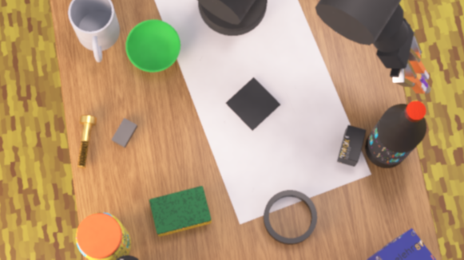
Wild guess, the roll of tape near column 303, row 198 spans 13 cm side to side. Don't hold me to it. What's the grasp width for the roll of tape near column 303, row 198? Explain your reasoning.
Distance from the camera ≈ 178.1 cm
Endpoints: (263, 217), (316, 217)
Size in the image = 316 − 263 = 53 px
Focal length ≈ 1010 px
True size = distance from the camera × size in the image / focal length = 178.1 × 53 / 1010 = 9.3 cm
